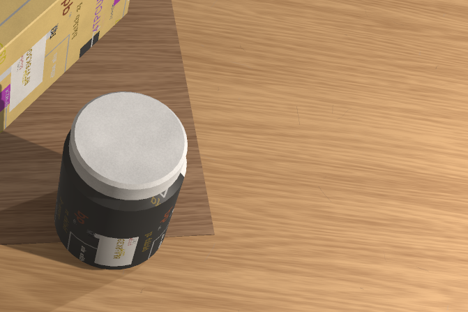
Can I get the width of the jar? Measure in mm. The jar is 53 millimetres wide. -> 53
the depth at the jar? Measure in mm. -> 417
